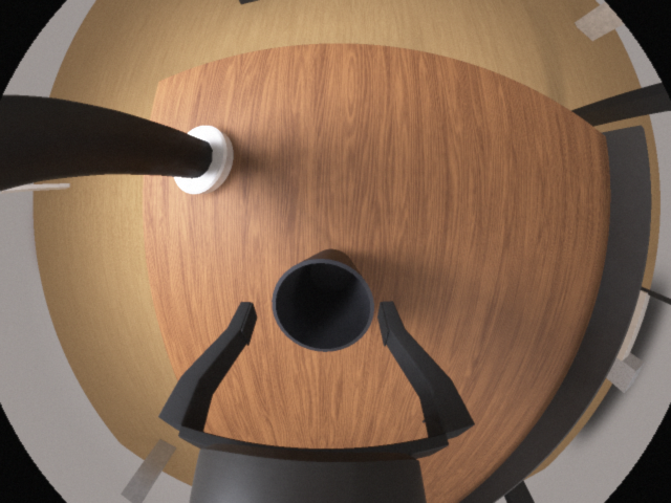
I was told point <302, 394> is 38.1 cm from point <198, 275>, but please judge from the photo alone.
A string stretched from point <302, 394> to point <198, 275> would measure 24.1 cm.
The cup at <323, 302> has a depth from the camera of 24.6 cm.
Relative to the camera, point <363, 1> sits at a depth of 71.1 cm.
